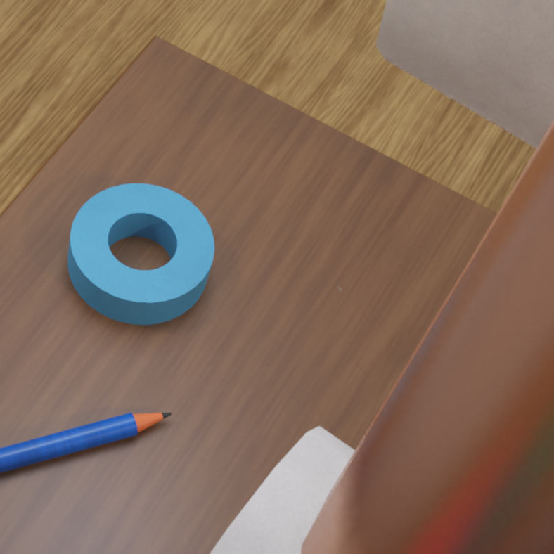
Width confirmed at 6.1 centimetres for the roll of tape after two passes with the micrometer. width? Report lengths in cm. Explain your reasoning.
Actual size ≈ 6.1 cm, as given
So the width is 6.1 cm.
